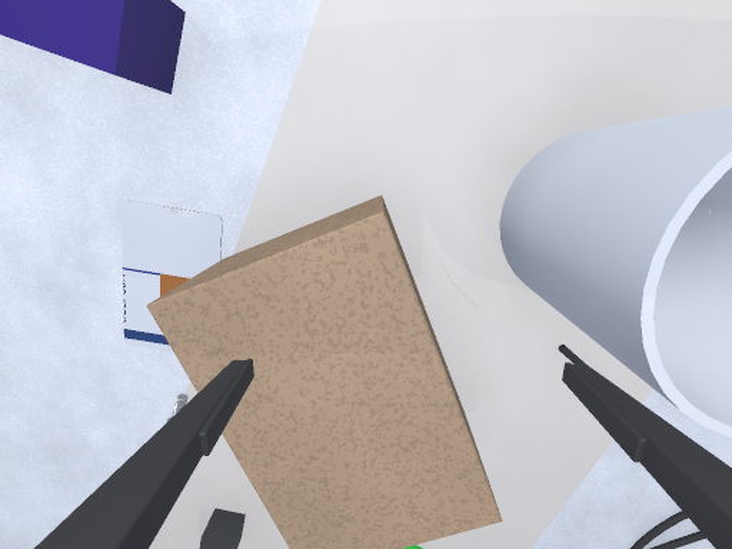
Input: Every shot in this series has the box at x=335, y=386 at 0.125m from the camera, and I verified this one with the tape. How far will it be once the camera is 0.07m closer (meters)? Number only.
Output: 0.055
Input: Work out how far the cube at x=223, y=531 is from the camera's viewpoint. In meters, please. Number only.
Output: 0.213
